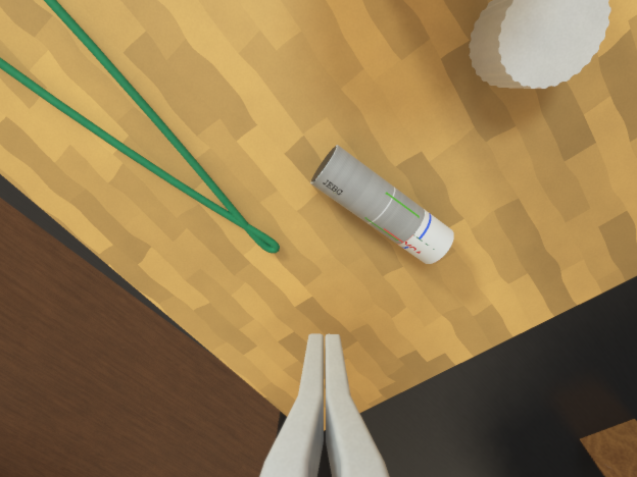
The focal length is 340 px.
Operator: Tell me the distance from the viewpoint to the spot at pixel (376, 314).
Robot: Around 7.8in.
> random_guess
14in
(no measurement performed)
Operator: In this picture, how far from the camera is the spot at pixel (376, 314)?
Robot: I'd say 7.8in.
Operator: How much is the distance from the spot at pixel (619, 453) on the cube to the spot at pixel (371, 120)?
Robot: It comes to 10.7in.
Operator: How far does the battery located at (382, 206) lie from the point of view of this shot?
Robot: About 5.8in.
